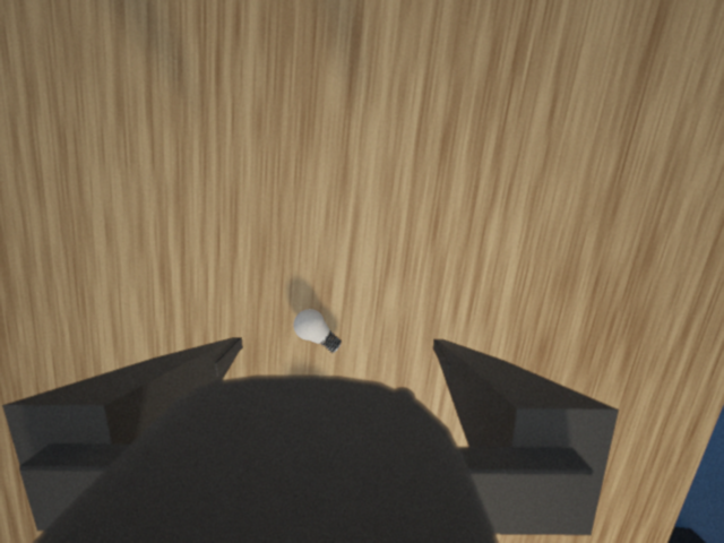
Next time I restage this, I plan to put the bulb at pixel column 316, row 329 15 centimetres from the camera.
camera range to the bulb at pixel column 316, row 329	17.8 centimetres
